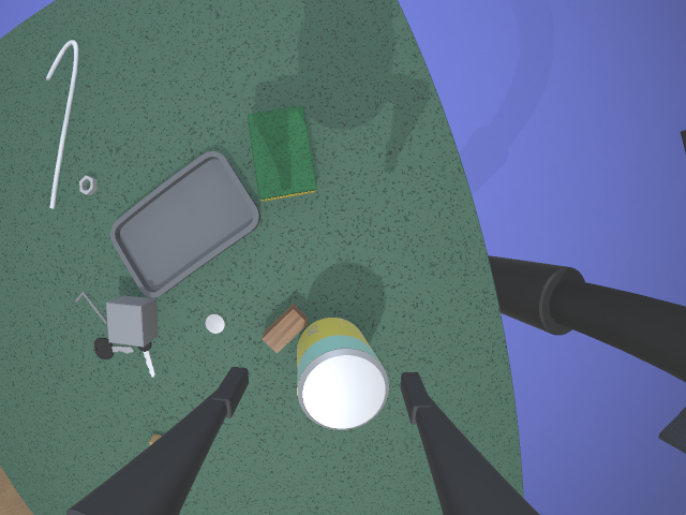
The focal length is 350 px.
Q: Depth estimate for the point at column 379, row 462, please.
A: Approx. 393 millimetres
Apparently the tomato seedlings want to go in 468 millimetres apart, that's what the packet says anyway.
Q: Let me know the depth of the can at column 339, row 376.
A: Approx. 263 millimetres
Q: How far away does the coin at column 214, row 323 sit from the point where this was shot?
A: Approx. 354 millimetres
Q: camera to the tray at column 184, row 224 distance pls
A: Approx. 341 millimetres
